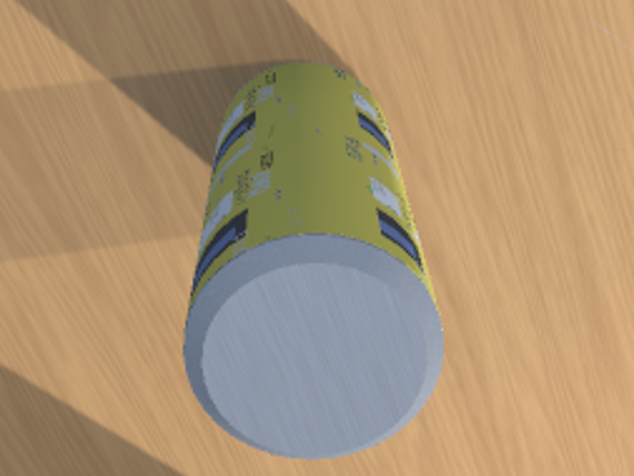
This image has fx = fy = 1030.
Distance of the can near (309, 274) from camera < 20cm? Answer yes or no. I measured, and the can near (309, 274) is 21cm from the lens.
No.
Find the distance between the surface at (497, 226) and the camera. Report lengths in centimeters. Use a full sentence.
The depth at the surface at (497, 226) is 36cm.
